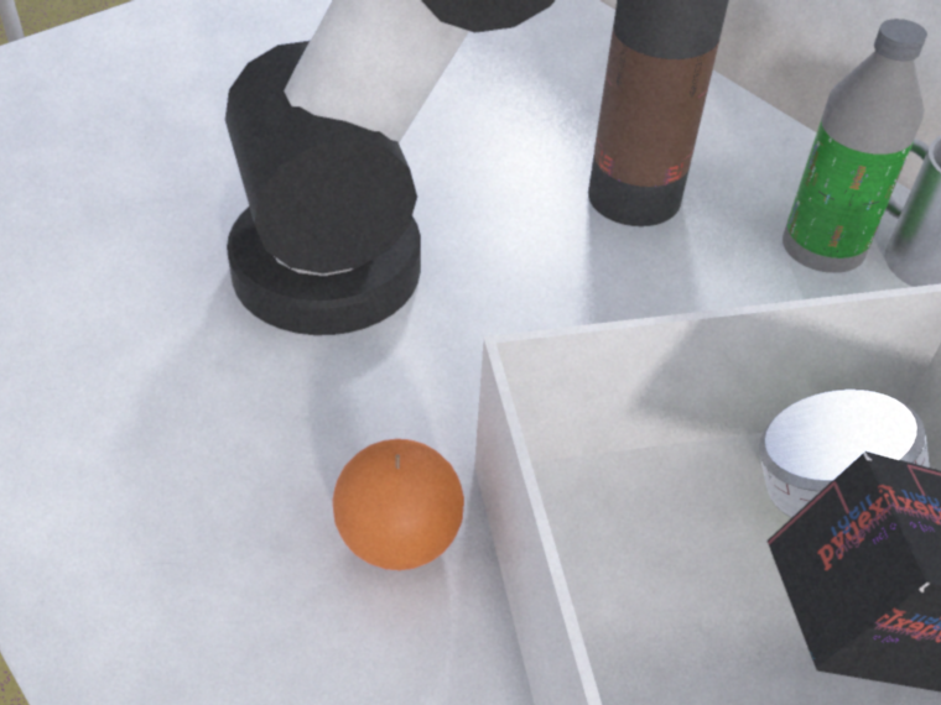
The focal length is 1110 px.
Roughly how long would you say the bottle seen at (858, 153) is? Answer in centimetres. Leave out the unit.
18.8
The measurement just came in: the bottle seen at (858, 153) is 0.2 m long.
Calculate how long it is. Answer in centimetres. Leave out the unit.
20
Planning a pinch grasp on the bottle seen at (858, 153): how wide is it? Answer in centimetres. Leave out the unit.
6.7
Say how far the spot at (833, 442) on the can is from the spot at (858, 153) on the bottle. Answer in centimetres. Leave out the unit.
28.6
